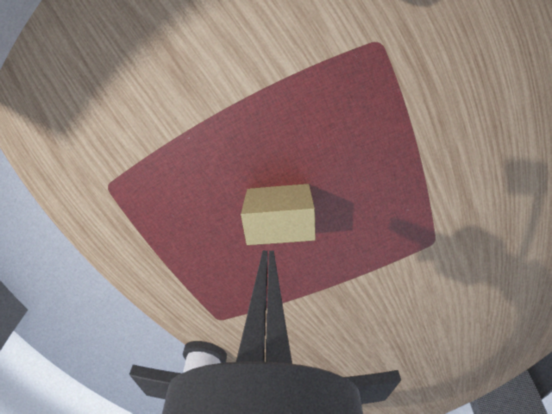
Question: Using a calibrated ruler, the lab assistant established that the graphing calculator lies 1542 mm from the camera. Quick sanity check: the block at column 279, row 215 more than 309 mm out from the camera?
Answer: No

